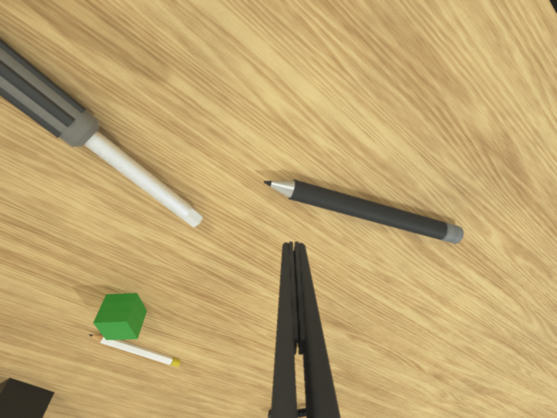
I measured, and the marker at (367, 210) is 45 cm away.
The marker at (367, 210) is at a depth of 45 cm.
